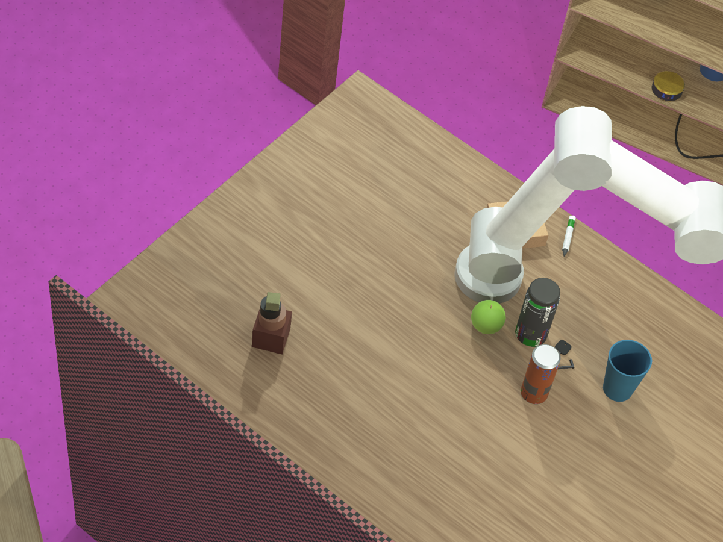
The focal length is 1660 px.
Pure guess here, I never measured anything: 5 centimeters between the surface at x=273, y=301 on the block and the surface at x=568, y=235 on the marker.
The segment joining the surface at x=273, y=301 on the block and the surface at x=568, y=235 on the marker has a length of 67 centimeters.
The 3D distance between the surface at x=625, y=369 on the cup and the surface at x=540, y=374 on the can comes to 21 centimeters.
